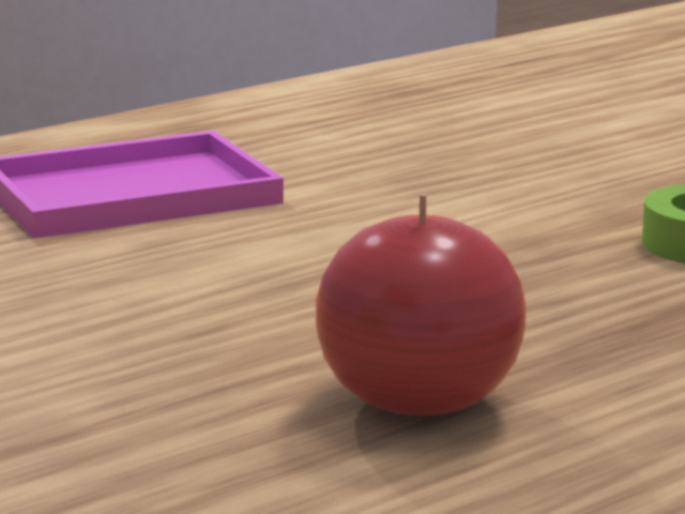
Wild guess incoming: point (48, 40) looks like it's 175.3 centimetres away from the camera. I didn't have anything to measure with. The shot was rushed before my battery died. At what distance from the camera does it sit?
129.7 centimetres
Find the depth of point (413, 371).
66.2 centimetres
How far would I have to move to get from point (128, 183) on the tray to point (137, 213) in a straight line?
5.1 centimetres
